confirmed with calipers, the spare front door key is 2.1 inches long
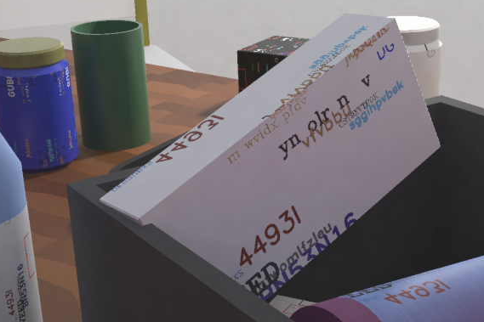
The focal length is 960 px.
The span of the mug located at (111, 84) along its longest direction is 5 inches.
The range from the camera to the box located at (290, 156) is 18.9 inches.
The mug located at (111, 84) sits 34.7 inches from the camera.
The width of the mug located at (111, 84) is 2.5 inches.
